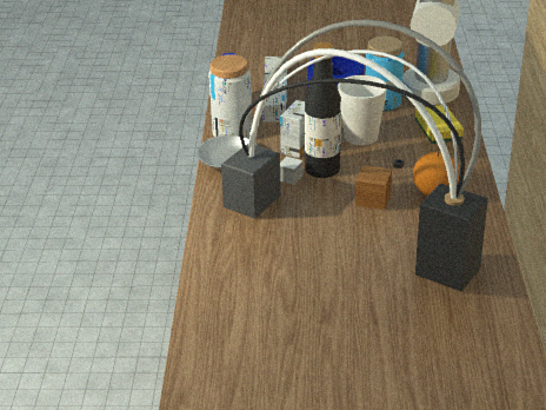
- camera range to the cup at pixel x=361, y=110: 5.8 feet.
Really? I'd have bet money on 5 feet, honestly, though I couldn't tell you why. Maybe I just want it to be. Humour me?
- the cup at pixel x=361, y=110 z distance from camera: 5.8 feet.
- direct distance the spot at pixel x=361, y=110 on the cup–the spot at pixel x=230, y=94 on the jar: 0.8 feet.
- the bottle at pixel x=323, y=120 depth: 5.5 feet.
